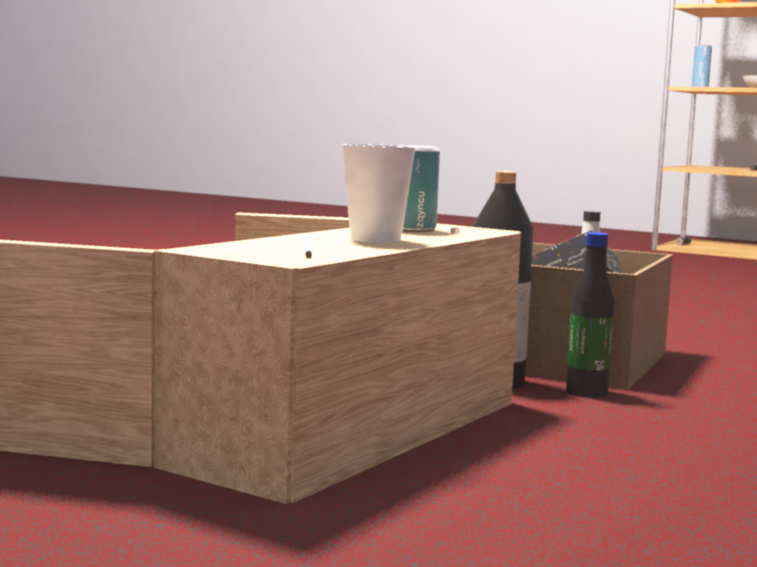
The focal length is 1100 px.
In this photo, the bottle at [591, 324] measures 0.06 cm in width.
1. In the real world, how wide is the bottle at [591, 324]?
Roughly 0.06m. The 0.06 cm figure must have the wrong number or unit.
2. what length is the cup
0.11m.
